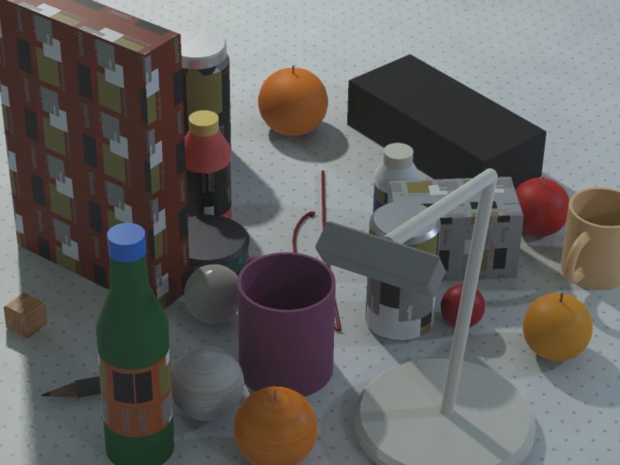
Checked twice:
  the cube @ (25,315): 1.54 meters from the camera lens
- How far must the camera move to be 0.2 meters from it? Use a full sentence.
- That would be 1.34 meters.
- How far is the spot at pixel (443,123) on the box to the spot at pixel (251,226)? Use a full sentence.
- Between the spot at pixel (443,123) on the box and the spot at pixel (251,226), the distance is 0.24 meters.
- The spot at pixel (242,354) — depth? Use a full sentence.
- Relative to the camera, the spot at pixel (242,354) sits at a depth of 1.49 meters.
